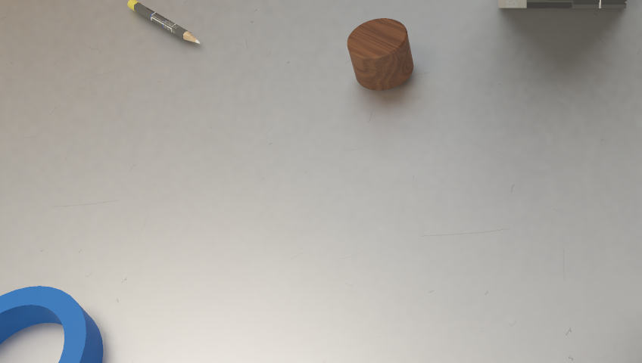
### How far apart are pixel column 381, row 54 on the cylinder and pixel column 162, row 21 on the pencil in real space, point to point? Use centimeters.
24.8 centimetres

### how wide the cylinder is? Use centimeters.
4.6 centimetres

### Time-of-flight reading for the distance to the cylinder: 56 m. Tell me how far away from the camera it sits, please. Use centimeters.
I think there's been a mix-up: it looks like 56 centimetres, not 56 m.

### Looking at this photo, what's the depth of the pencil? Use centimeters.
70.4 centimetres

